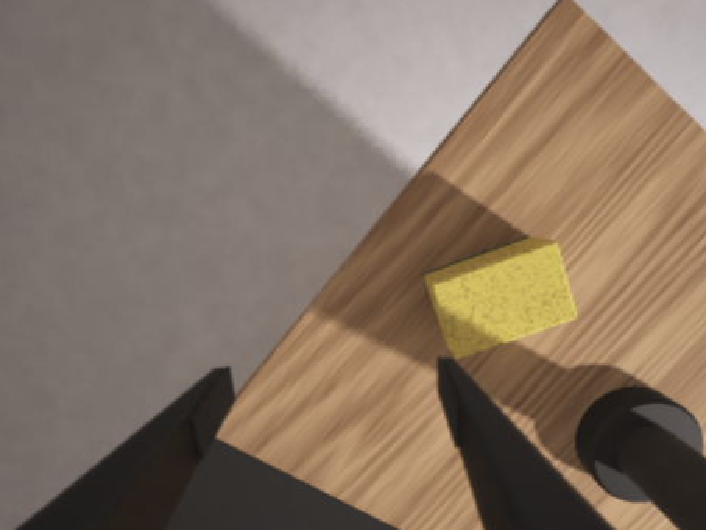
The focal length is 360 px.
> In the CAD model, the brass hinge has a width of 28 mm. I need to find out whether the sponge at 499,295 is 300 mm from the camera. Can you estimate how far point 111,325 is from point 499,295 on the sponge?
Approximately 1342 mm
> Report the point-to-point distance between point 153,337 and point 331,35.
Approximately 1108 mm
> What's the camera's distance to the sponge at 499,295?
Approximately 231 mm
